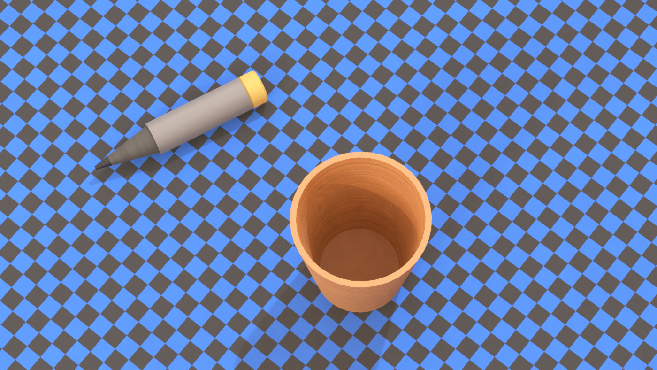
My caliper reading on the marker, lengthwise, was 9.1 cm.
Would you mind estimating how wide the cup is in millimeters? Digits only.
62
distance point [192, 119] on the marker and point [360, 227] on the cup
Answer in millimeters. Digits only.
97
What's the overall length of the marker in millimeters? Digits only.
91
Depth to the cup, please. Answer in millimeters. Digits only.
829
